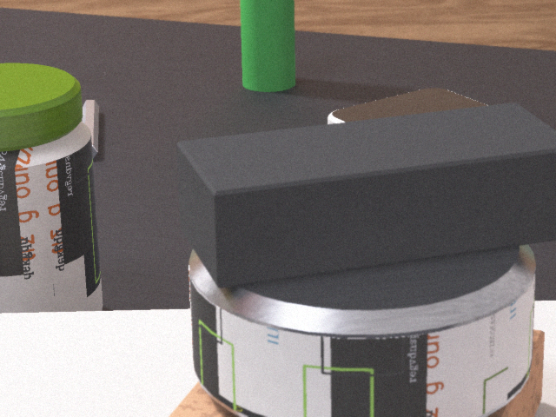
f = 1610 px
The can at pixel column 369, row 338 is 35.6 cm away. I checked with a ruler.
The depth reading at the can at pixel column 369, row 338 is 35.6 cm.
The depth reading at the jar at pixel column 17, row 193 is 55.3 cm.
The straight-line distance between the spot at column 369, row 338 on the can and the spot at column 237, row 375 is 3.6 cm.
